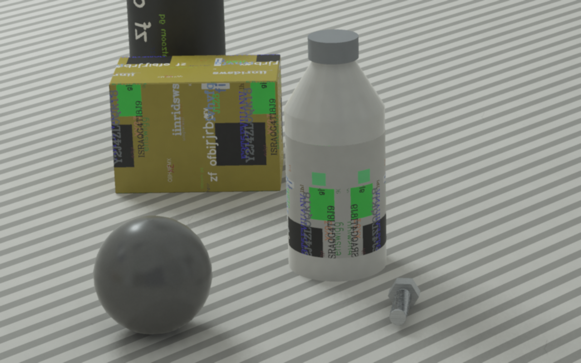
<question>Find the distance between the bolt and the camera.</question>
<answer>1113 mm</answer>
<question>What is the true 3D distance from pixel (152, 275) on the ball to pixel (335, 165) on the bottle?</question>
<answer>142 mm</answer>
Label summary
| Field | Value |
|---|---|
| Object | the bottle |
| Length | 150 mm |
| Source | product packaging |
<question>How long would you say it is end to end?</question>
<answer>150 mm</answer>
